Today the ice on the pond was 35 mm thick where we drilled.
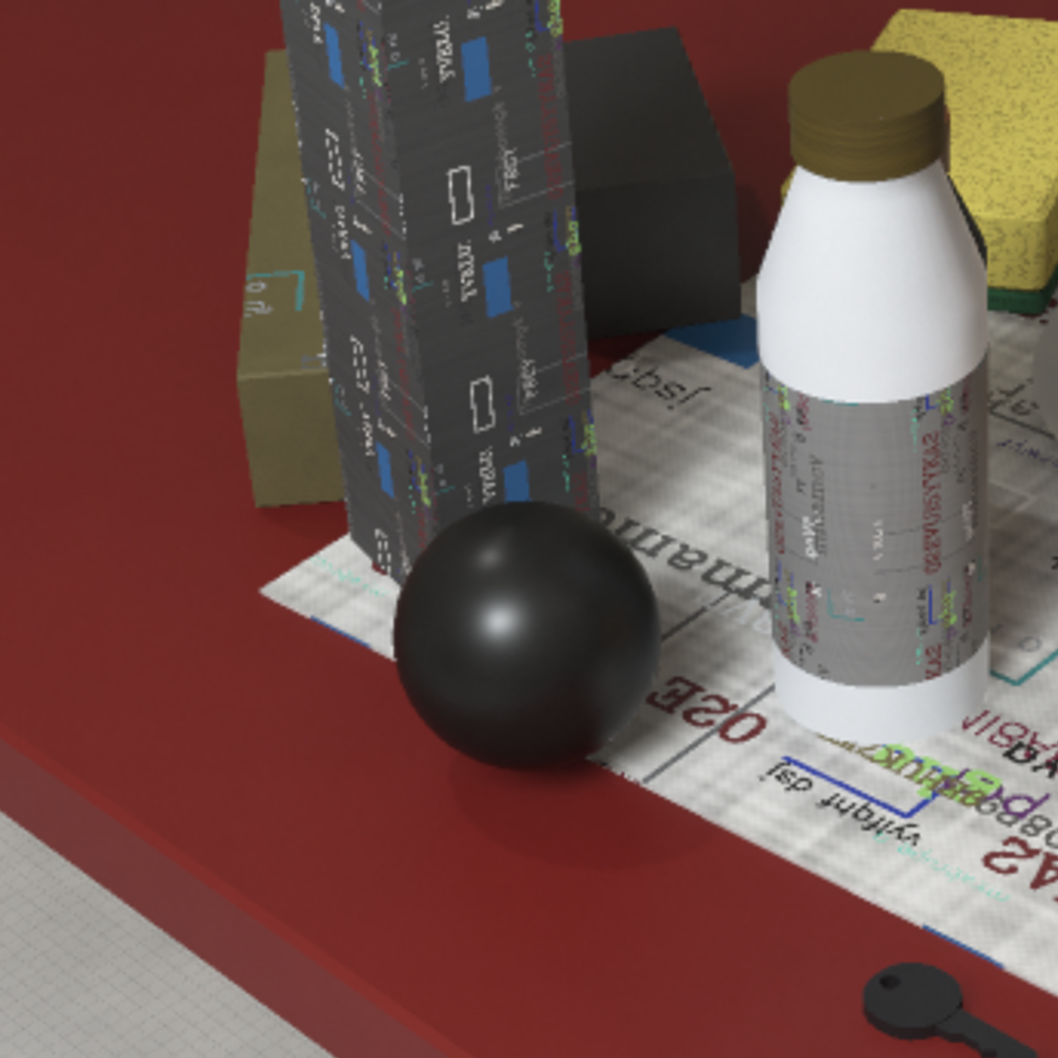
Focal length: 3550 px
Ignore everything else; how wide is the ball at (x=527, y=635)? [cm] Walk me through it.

Distance ~ 73.3 cm
Edge pixels: (392, 636), (659, 636)
Size in pixels = 659 - 392 = 267 px
Real size = distance * size in pixels / focal length = 73.3 * 267 / 3550 = 5.5 cm
